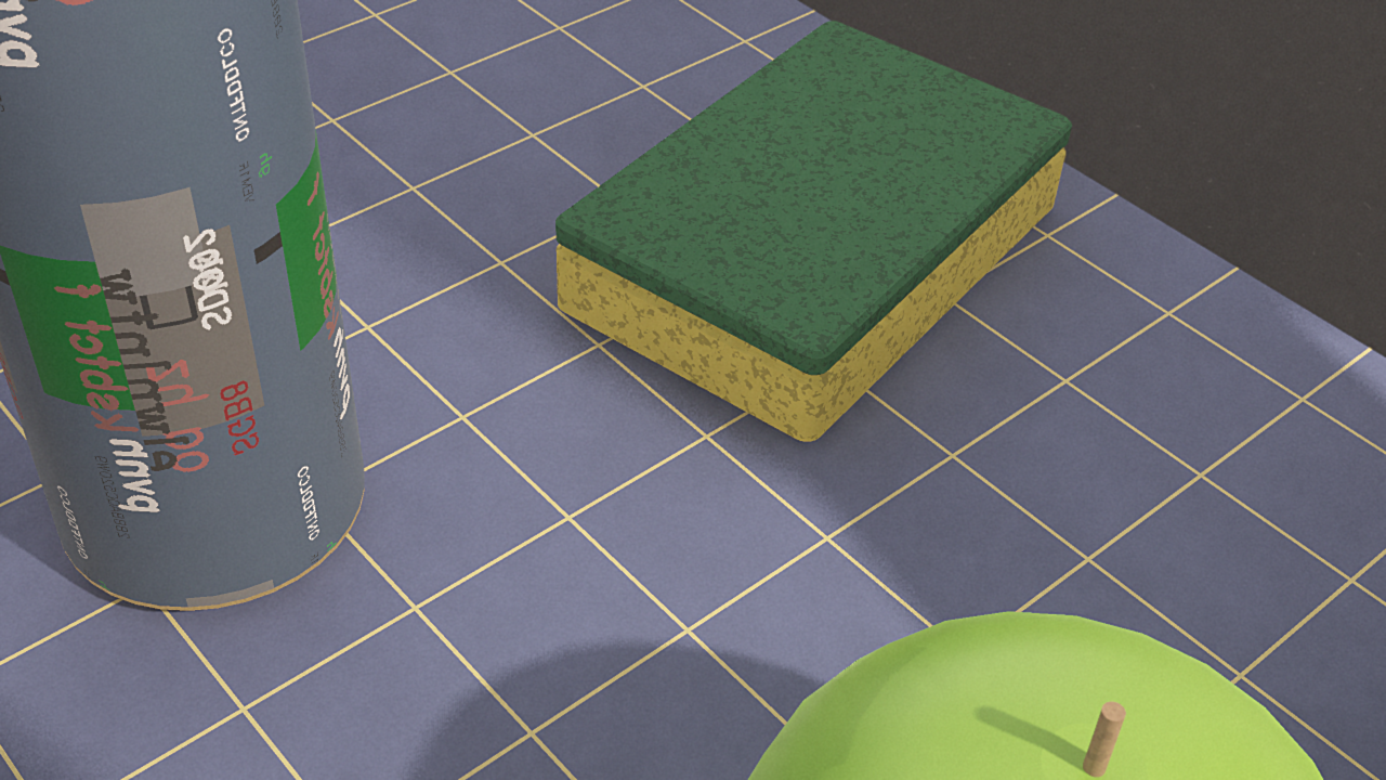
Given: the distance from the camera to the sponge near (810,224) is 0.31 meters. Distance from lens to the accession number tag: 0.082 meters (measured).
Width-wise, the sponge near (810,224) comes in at 0.064 meters.
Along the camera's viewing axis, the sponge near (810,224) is 0.31 meters out.
